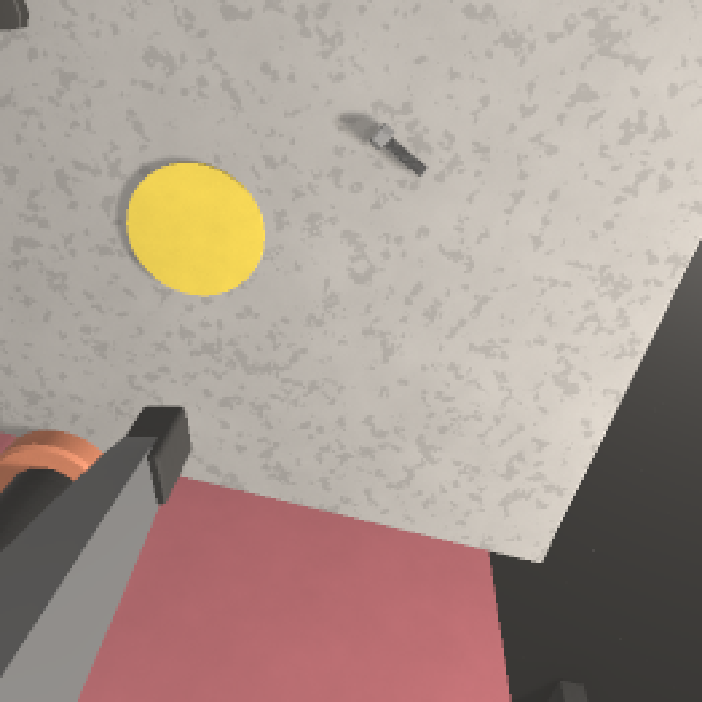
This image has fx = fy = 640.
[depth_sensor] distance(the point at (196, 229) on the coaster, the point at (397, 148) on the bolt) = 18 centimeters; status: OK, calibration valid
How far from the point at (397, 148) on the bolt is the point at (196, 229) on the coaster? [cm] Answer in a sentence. Between the point at (196, 229) on the coaster and the point at (397, 148) on the bolt, the distance is 18 centimeters.
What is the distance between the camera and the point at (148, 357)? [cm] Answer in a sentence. The distance from the camera to the point at (148, 357) is 60.2 centimeters.
